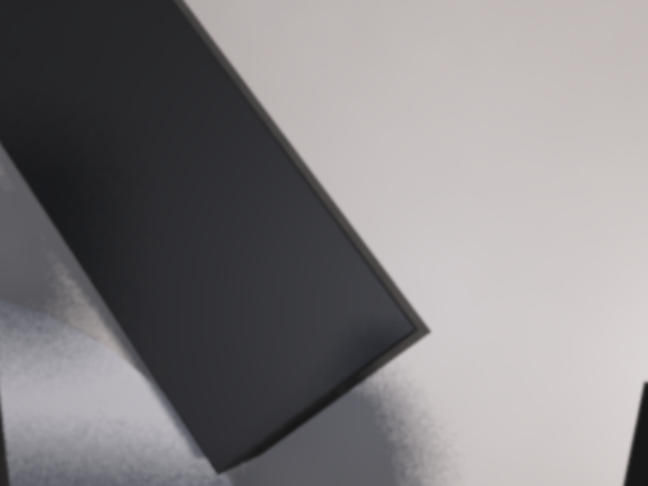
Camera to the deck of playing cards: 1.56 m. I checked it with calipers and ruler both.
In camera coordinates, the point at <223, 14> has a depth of 0.284 m.
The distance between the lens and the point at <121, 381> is 0.261 m.
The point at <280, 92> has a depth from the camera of 0.277 m.
